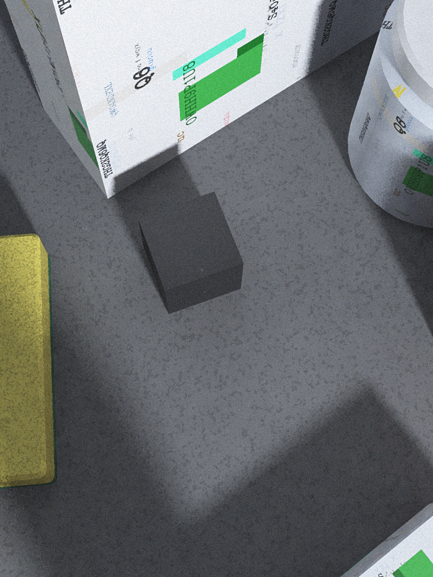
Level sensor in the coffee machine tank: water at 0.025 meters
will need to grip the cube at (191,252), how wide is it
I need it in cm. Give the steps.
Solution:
Depth: about 38.2 cm
Endpoints: (151, 266), (233, 237)
Apparent size = sqrt((233 - 151)^2 + (266 - 237)^2) = 87 px
Focal length: about 870 px
Actual size = depth * apparent size / focal length = 38.2 * 87 / 870 = 3.8 cm
